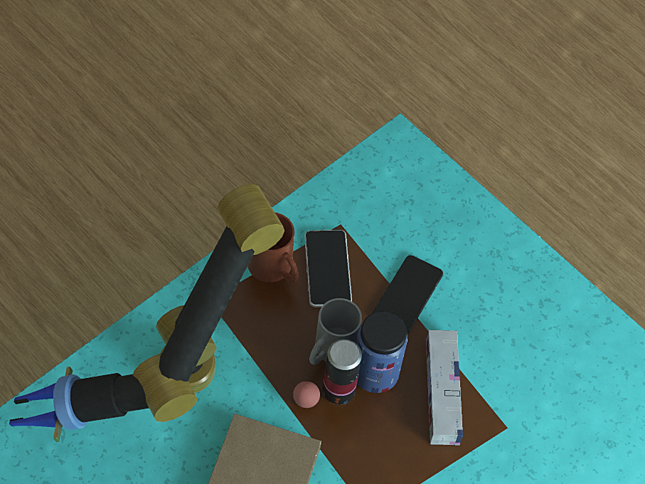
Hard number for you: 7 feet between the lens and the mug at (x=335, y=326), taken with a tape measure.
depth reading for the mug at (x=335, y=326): 7 feet
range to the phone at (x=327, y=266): 7 feet
